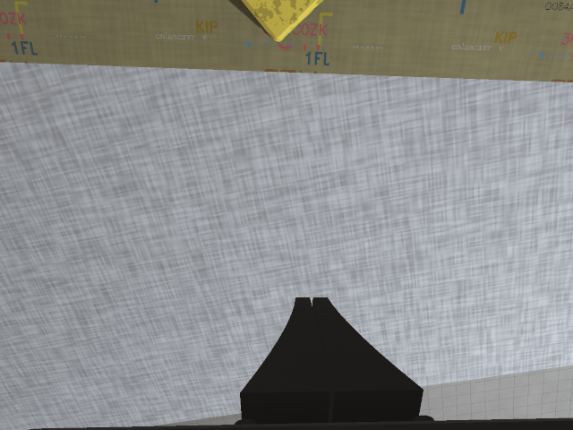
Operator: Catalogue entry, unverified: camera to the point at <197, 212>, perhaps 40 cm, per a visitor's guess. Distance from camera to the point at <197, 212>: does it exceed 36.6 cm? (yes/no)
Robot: no
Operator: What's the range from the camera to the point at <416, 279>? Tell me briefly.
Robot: It's roughly 29.4 cm from the lens.
